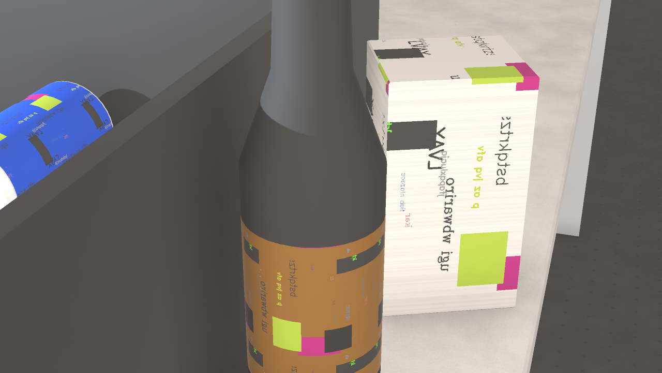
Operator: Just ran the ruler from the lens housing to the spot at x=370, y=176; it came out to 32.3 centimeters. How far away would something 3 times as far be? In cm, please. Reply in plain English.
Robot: That comes to 96.9 centimeters.
